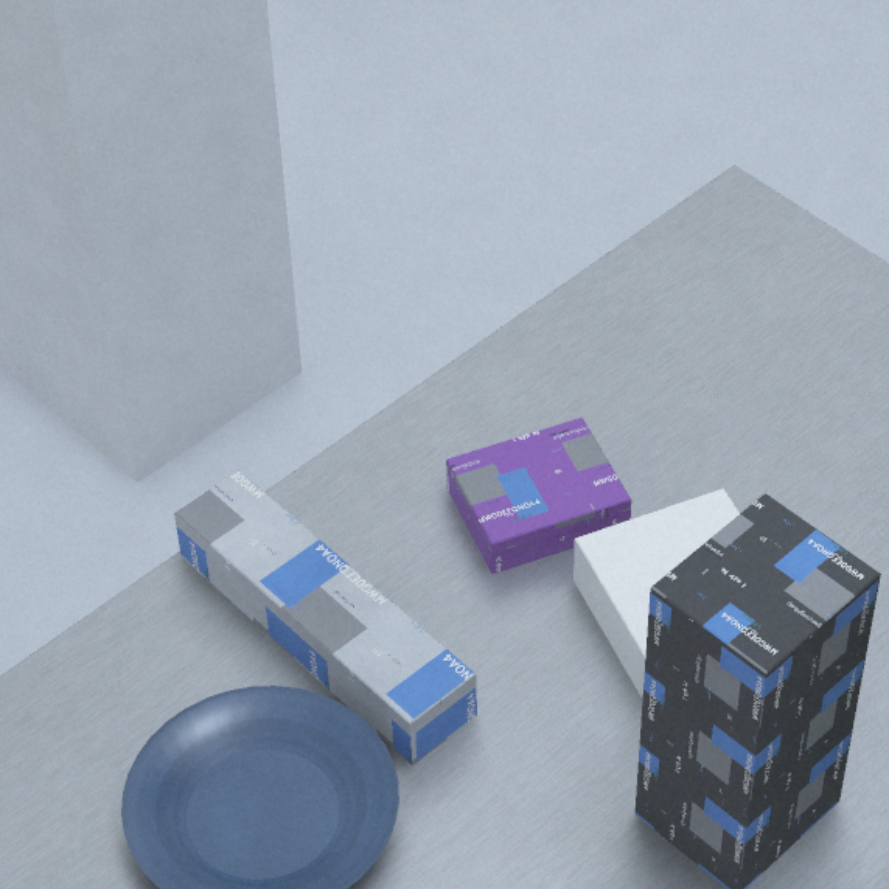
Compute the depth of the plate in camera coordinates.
1.25 m.
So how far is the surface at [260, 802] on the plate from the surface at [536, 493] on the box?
0.24 m.
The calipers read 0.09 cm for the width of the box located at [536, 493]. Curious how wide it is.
That 0.09 cm doesn't fit this picture. I'd estimate 0.09 m.
